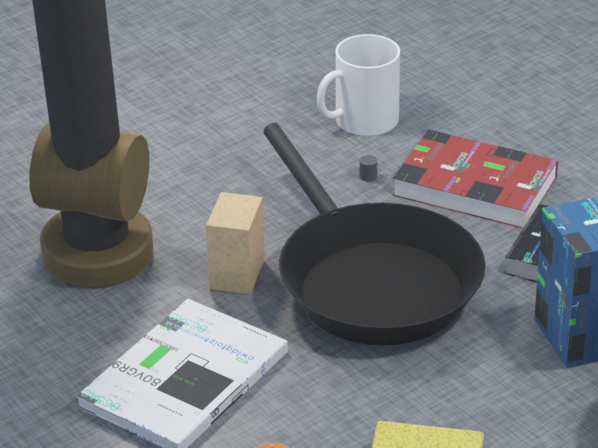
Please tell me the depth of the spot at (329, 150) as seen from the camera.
2.6 m.
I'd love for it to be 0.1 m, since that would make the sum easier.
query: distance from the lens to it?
2.6 m.
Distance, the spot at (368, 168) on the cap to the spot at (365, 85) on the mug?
0.12 m.
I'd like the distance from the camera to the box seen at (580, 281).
2.17 m.
